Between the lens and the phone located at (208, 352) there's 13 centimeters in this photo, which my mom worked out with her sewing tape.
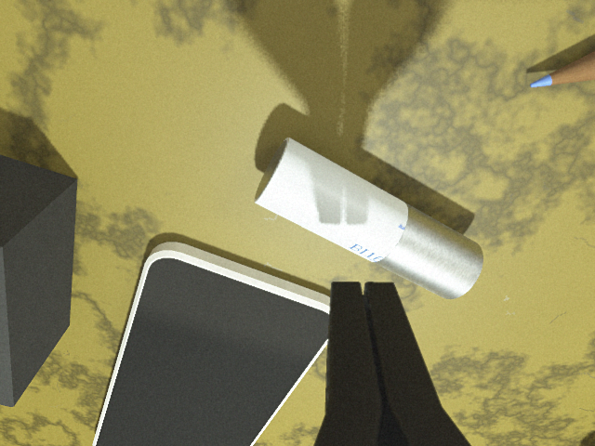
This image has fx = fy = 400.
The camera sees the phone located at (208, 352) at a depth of 13 centimeters.
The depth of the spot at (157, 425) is 16 centimeters.
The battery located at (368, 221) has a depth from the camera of 9 centimeters.
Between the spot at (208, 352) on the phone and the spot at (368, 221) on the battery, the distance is 7 centimeters.
